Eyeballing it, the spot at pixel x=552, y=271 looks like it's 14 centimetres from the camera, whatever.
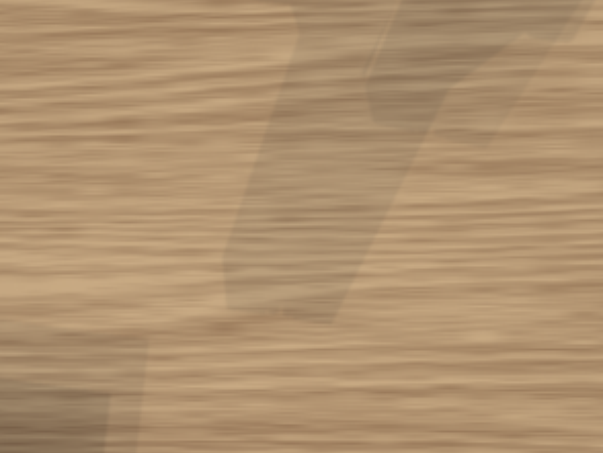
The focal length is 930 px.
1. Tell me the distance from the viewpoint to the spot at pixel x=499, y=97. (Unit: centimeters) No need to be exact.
approximately 17 centimetres
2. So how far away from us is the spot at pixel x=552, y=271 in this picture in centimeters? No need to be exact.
approximately 17 centimetres
